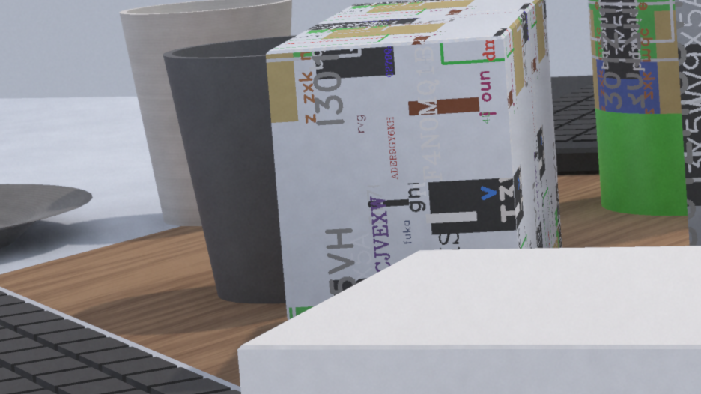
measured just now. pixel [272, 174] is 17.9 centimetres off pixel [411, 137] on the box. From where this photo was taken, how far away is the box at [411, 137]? About 69.6 centimetres.
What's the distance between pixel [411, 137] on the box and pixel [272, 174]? 17.9 centimetres.
